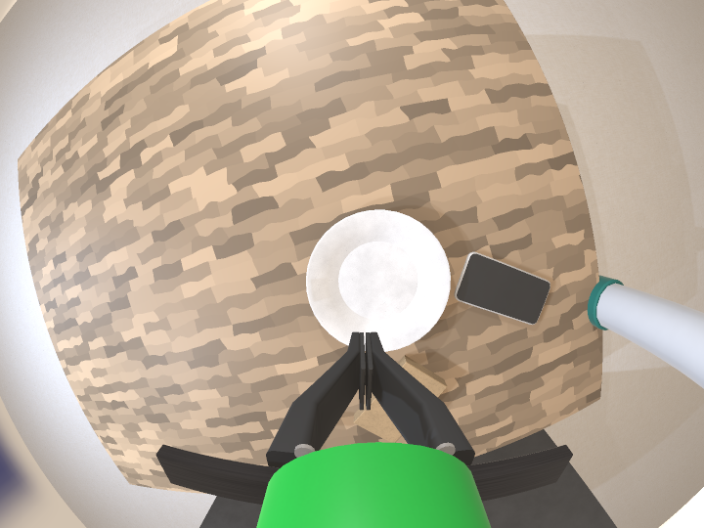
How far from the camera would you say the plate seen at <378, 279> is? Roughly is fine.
42 centimetres
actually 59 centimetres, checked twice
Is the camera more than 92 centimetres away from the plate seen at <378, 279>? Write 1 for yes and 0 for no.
0
